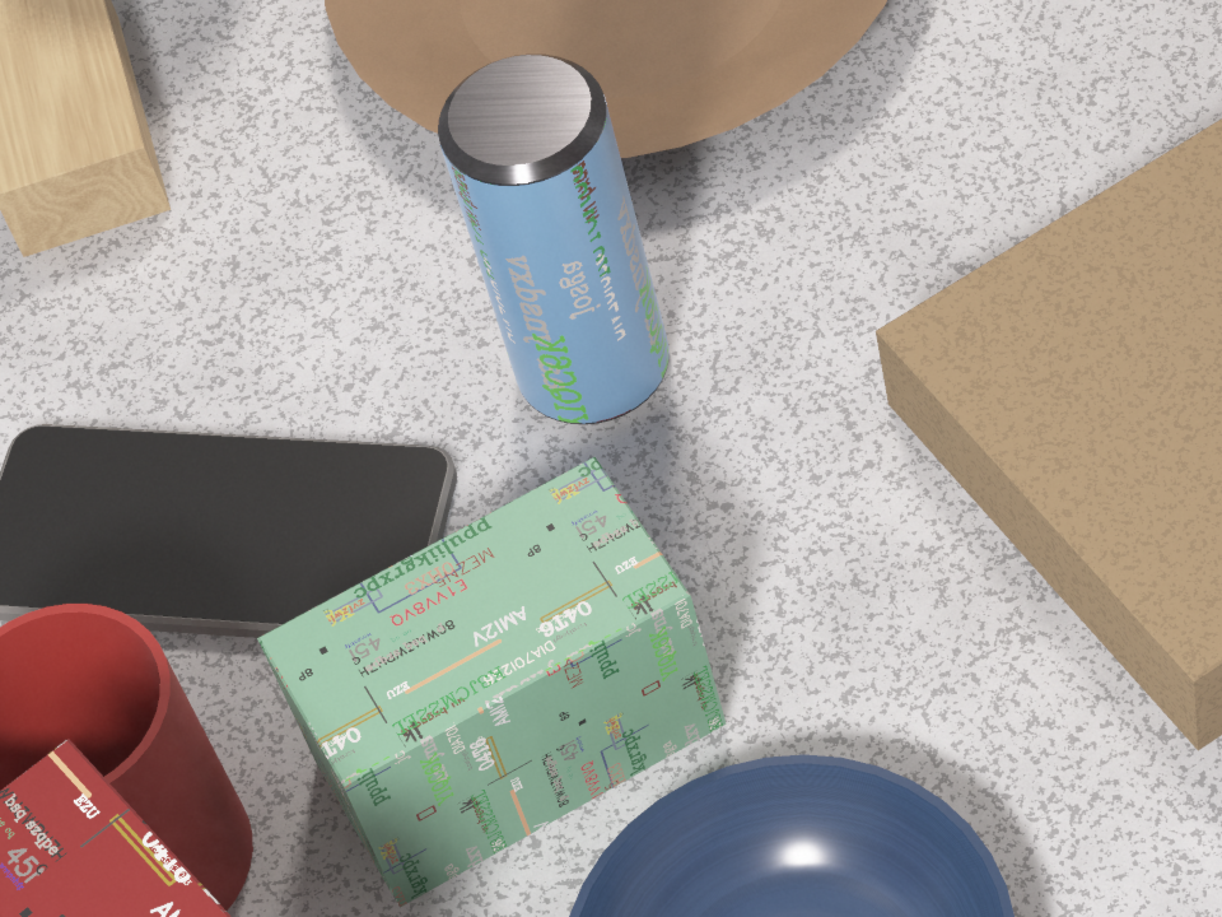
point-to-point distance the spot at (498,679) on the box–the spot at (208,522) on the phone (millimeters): 176
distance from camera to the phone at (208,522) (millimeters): 1140
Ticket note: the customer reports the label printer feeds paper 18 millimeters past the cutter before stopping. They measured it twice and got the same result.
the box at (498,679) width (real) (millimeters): 119
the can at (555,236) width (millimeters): 52
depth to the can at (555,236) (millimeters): 1070
